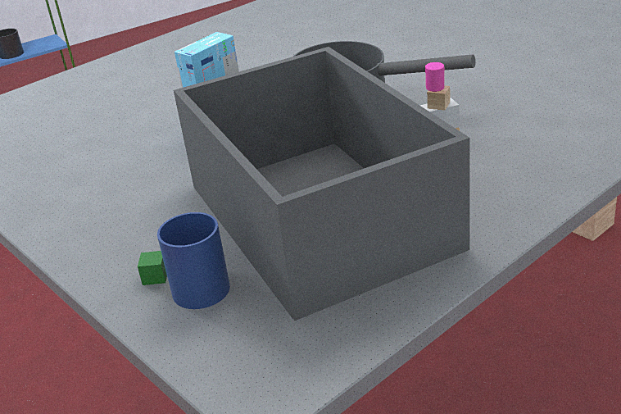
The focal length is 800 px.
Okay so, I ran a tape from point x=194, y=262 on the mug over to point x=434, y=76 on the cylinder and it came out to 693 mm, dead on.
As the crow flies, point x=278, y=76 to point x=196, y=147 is 245 mm.
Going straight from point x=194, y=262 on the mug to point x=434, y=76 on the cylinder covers 693 mm.
